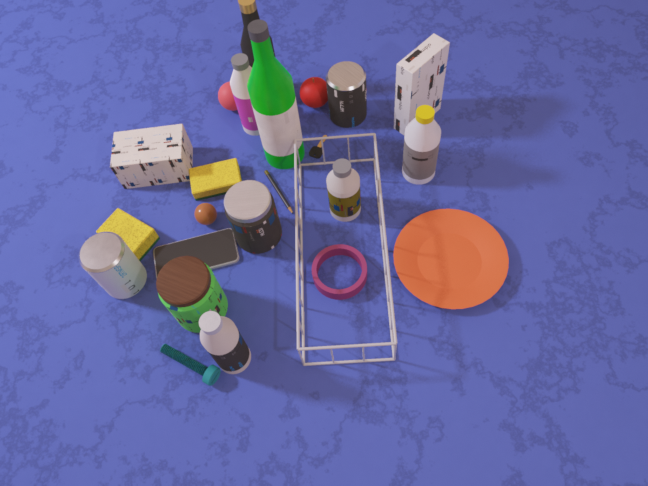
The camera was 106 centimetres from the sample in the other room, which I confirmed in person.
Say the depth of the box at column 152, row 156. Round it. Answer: 103 centimetres
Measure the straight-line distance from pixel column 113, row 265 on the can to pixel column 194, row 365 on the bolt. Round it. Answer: 20 centimetres
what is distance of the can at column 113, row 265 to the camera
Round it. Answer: 89 centimetres
